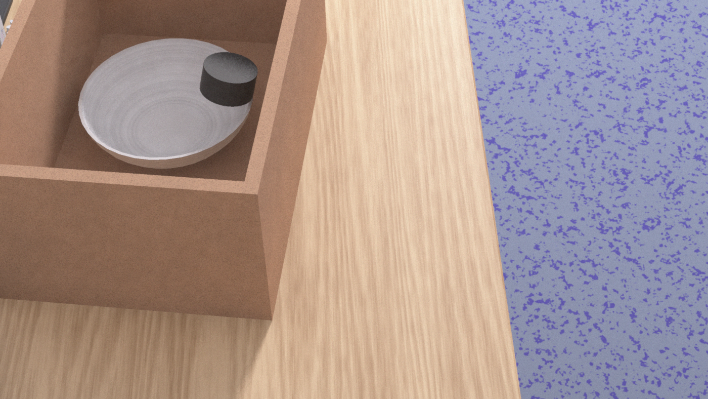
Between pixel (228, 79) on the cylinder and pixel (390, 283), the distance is 254 mm.
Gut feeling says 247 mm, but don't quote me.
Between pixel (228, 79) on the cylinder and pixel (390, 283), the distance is 254 mm.
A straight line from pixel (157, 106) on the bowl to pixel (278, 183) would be 256 mm long.
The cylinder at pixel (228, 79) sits 1236 mm from the camera.
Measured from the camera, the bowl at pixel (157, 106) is 1333 mm away.
